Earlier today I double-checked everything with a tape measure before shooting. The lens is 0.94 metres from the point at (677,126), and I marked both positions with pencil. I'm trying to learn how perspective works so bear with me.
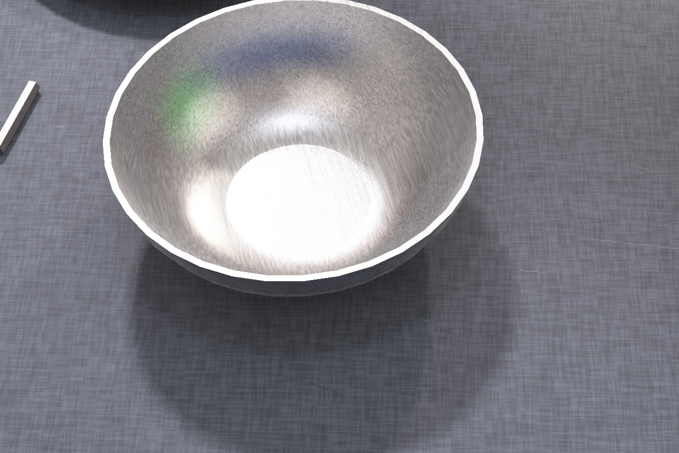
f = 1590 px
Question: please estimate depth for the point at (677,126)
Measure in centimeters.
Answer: 94 cm

